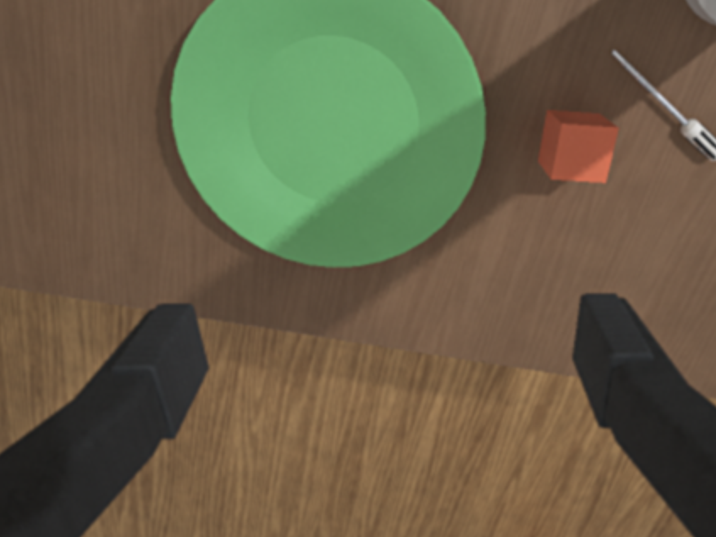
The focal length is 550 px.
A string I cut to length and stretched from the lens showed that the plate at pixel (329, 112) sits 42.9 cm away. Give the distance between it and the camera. Depth: 42.9 cm.
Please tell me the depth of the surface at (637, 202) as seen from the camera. It's 45.3 cm away.
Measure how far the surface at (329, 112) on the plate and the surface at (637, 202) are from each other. I get 27.3 cm.
